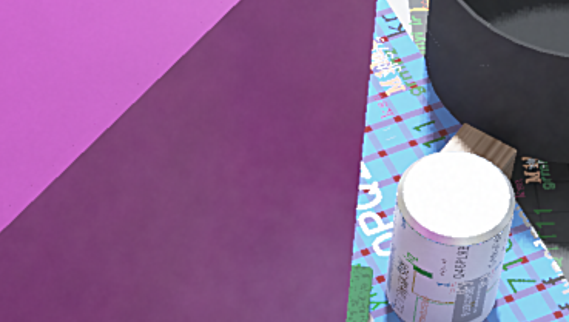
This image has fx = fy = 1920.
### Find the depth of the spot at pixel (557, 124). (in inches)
52.2 in.

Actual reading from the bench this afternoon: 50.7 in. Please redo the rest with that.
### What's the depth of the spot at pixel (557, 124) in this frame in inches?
50.7 in.

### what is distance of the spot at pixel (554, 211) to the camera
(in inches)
51 in.

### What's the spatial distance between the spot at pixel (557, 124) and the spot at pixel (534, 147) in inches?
1.2 in.

